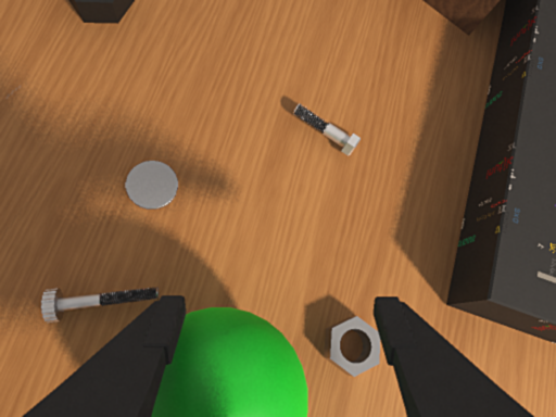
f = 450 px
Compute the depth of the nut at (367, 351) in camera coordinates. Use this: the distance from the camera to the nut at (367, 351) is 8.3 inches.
It's 8.3 inches, as stated.

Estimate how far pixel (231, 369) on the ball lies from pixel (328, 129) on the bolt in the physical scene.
I get 5.5 inches.

